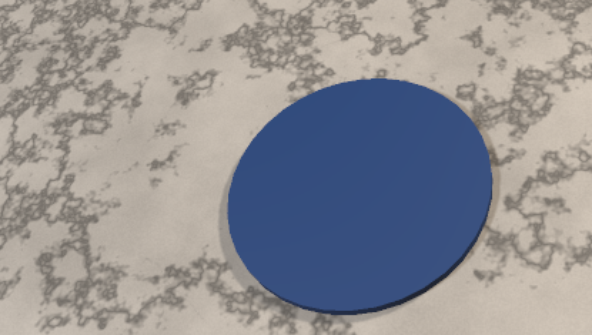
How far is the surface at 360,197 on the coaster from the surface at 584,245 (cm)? About 8.3cm.
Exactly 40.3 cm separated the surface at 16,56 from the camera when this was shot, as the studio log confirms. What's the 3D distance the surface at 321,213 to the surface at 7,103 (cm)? About 17cm.
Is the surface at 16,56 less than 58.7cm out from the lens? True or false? True.
